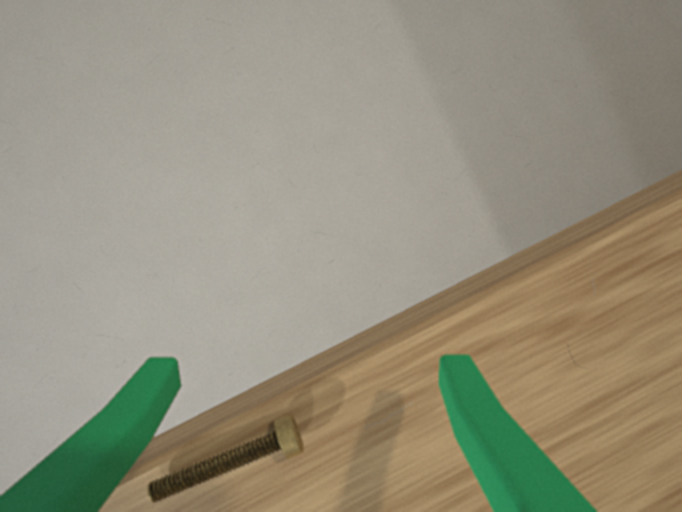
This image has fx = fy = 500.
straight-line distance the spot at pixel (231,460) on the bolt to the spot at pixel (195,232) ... 697 mm
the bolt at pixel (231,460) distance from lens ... 138 mm
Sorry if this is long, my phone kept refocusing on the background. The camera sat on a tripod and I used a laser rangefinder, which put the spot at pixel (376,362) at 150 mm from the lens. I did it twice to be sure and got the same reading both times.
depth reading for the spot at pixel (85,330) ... 790 mm
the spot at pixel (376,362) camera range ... 150 mm
